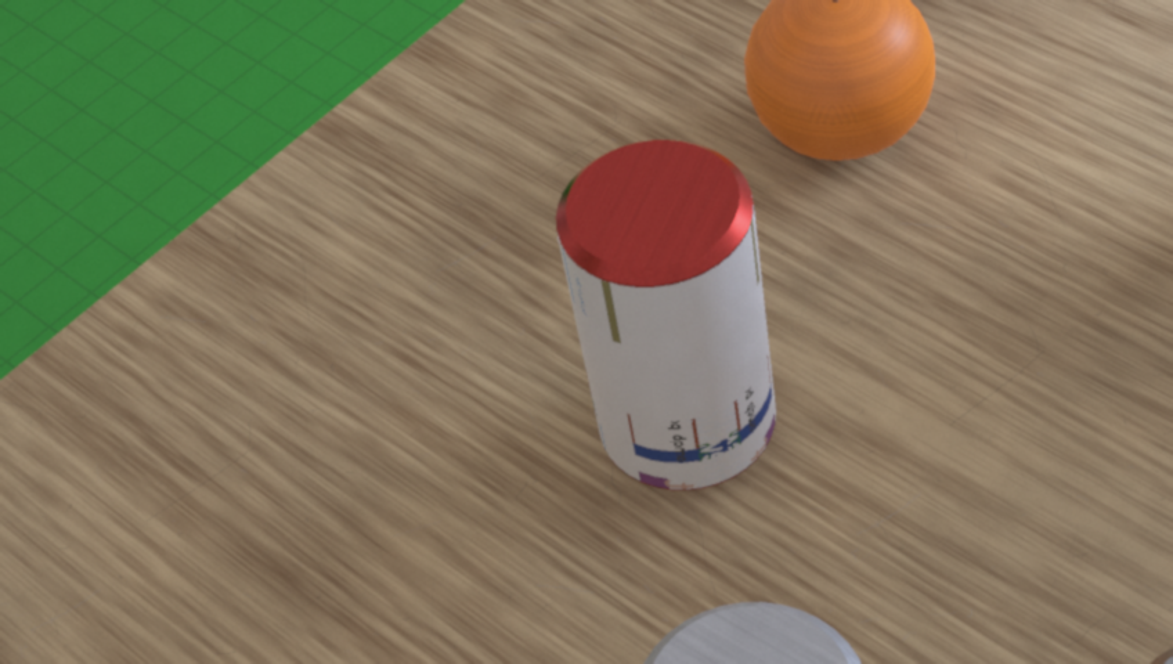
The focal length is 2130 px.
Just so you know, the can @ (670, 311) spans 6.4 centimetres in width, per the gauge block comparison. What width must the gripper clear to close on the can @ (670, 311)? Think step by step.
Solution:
Real size = 6.4 cm (given)
Answer: 6.4 cm
